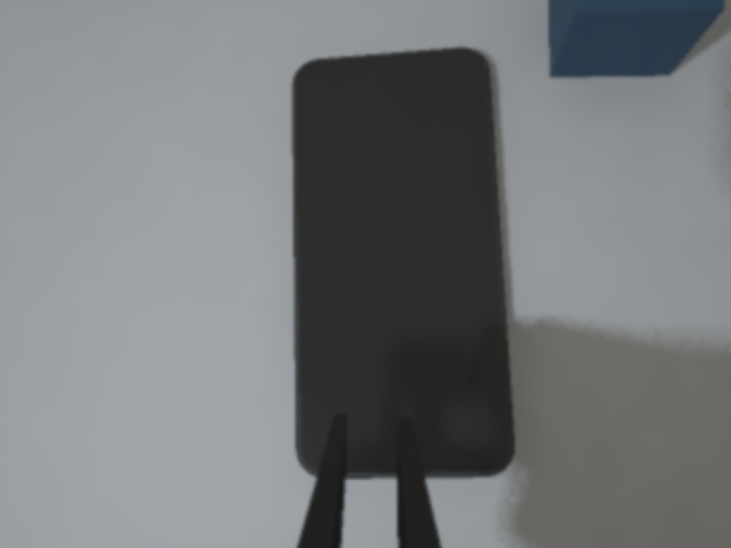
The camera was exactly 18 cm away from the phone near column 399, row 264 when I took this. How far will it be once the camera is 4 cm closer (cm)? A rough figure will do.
14
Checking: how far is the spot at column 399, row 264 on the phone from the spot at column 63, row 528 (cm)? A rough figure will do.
13
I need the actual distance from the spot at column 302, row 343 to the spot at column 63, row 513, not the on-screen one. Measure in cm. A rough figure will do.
9
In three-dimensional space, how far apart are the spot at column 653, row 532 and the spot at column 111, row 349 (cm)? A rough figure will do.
17
